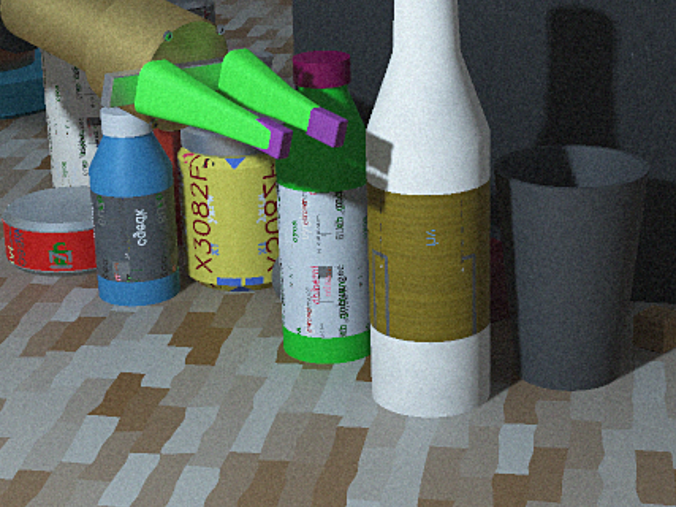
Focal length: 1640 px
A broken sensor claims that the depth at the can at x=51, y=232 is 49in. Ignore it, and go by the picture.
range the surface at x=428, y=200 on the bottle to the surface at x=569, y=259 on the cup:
3.2in.
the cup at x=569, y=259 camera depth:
31.7in.
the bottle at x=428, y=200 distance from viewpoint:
30.5in.
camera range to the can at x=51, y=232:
39.5in.
